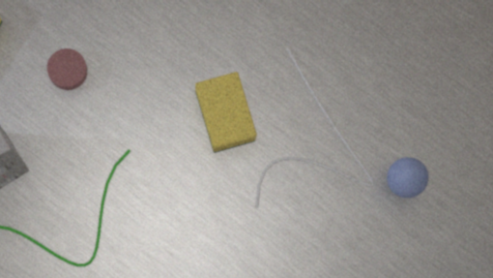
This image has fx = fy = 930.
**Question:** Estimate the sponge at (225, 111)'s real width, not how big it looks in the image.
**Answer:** Approximately 6 centimeters.

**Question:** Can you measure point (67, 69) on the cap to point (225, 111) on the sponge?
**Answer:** Approximately 23 centimeters.

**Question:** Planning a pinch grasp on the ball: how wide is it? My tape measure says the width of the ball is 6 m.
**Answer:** About 6 centimeters, going by the photo. Is 6 m a typo?

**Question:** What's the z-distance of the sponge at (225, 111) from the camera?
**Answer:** Approximately 129 centimeters.

